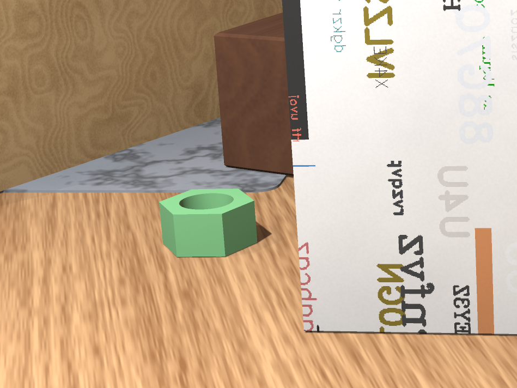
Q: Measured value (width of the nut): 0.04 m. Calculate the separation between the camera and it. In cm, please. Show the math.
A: Physical size ≈ 4.0 cm (as stated)
Edges: (161, 223), (255, 222)
Size in pixels = √((255 - 161)² + (223 - 222)²) = 94 px
Focal length ≈ 1560 px
Depth = focal length · physical size / size in pixels = 1560 · 4.0 / 94 = 66.4 cm
